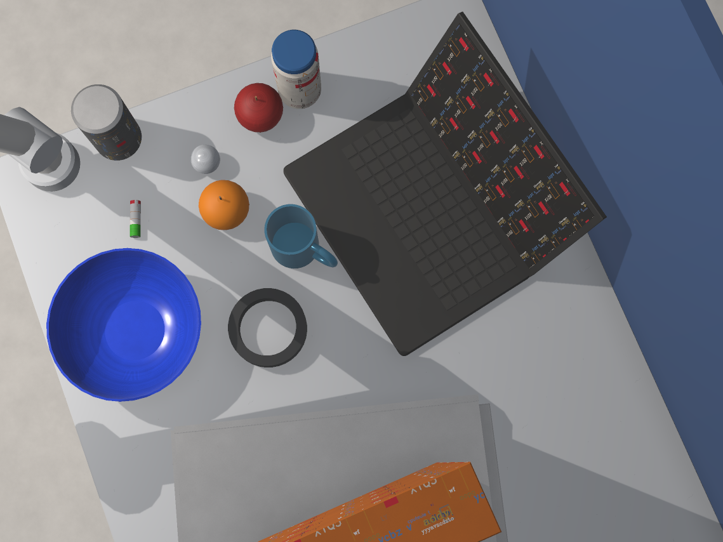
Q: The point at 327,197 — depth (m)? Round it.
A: 1.3 meters
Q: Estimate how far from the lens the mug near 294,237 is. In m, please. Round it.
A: 1.3 meters
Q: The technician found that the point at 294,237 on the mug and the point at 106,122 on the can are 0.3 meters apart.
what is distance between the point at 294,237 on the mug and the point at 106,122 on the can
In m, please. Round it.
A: 0.3 meters
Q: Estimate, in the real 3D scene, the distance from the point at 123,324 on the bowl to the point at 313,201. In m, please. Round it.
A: 0.3 meters
